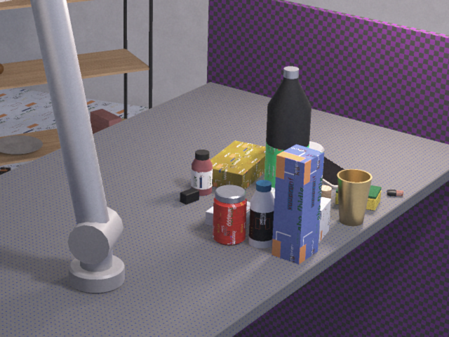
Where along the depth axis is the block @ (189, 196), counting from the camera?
2.62 metres

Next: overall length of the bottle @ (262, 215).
0.13 metres

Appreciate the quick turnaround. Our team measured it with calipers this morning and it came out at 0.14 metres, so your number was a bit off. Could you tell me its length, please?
0.14 metres

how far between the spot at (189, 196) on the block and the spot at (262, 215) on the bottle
0.26 metres

